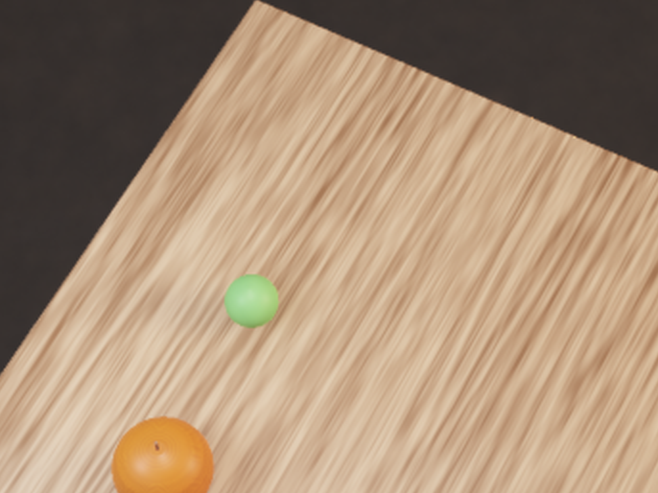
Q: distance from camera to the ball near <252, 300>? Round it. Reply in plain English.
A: Its depth is about 1.6 meters.
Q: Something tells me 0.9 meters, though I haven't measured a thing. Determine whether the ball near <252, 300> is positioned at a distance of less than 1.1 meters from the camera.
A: no
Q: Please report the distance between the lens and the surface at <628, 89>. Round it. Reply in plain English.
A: The surface at <628, 89> sits about 2.7 meters away.
